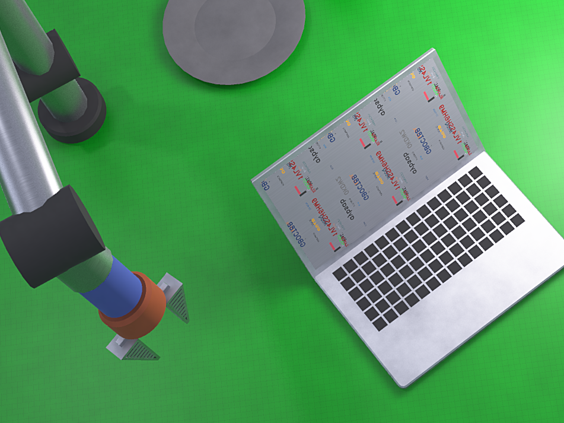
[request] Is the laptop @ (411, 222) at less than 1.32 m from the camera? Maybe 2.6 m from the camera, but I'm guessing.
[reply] No
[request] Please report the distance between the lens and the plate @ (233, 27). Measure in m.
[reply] Approximately 2.13 m
